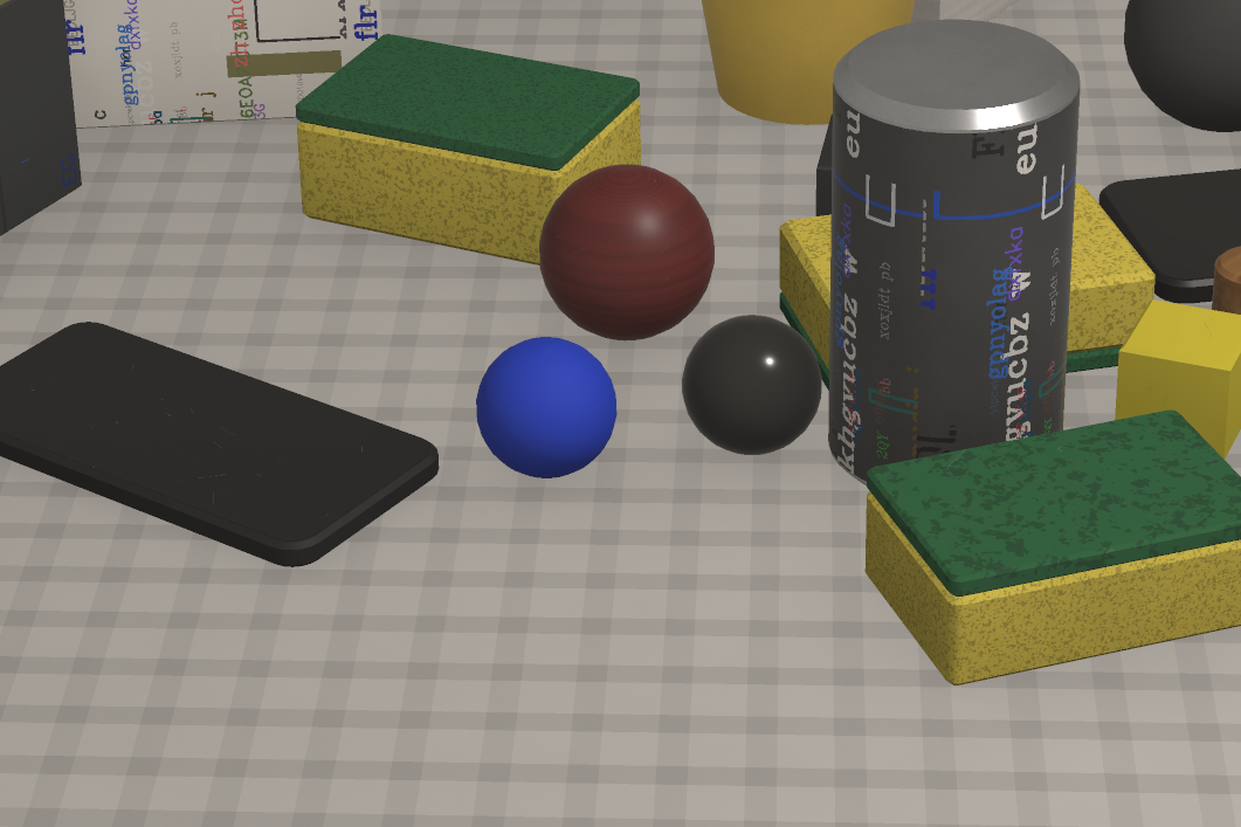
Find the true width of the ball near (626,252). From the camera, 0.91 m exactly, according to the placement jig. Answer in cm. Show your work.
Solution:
Depth ≈ 91.0 cm (given)
Edges: (539, 252), (714, 252)
Size in the image = 714 - 539 = 175 px
Focal length ≈ 3620 px
Physical size = depth × size in the image / focal length = 91.0 × 175 / 3620 = 4.4 cm
